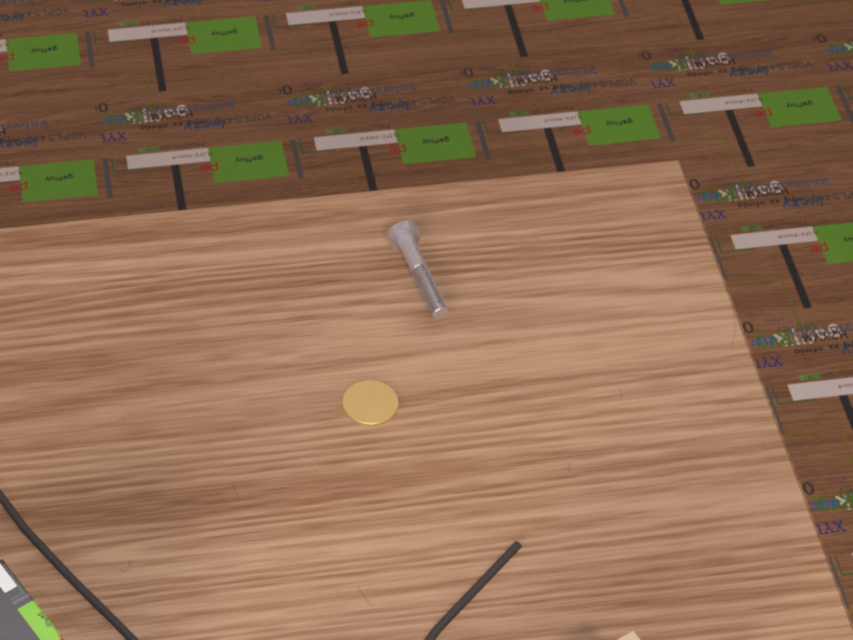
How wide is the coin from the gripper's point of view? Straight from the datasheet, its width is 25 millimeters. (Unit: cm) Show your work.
Actual size = 2.5 cm (from the question)
No estimate is needed, so the answer is 2.5 cm.
